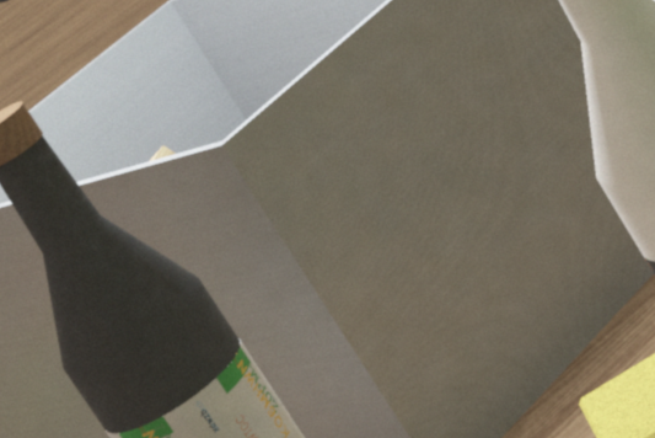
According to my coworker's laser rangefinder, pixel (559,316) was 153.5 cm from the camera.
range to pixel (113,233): 131 cm
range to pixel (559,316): 153.5 cm
